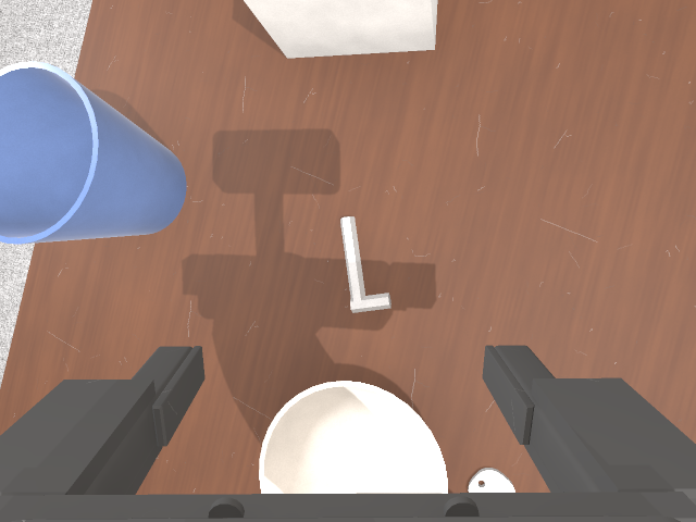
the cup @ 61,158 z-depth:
278 millimeters.
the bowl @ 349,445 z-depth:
263 millimeters.
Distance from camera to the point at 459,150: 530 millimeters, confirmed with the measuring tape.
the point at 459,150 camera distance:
530 millimeters.
